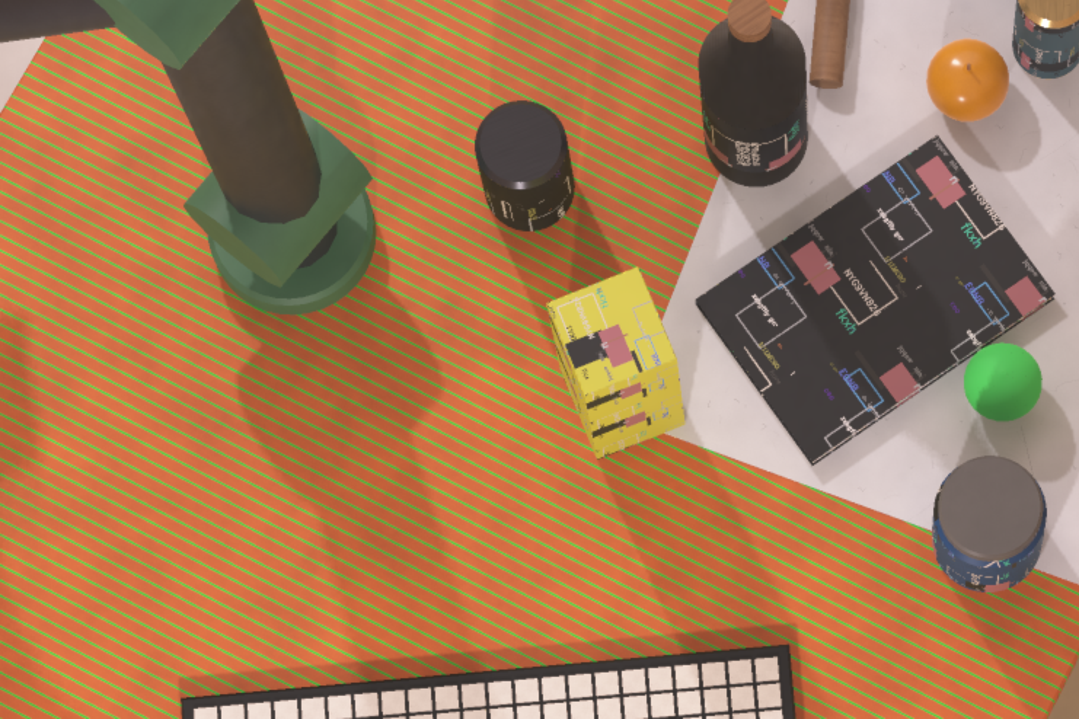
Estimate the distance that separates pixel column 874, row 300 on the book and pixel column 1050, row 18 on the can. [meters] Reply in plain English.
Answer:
Close to 0.25 m.
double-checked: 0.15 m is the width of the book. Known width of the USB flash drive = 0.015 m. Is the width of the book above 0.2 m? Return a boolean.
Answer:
False
